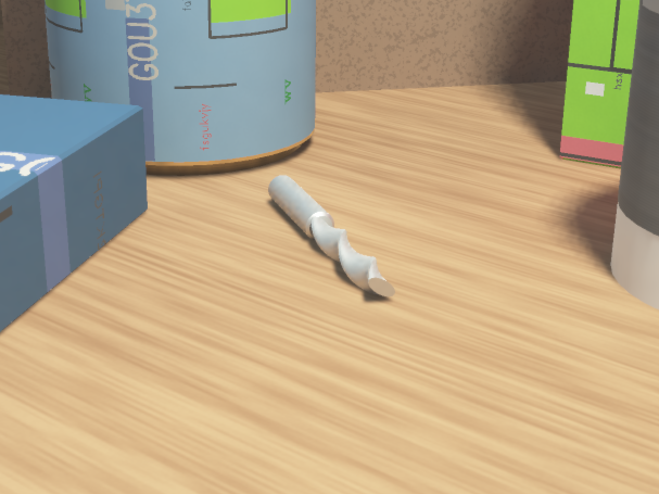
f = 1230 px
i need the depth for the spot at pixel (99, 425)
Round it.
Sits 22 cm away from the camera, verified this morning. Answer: It's 22 cm.
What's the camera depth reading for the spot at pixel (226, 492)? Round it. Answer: 20 cm from the camera.
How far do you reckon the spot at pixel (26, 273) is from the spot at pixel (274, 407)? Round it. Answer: 7 cm
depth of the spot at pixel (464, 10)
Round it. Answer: It's 45 cm away.
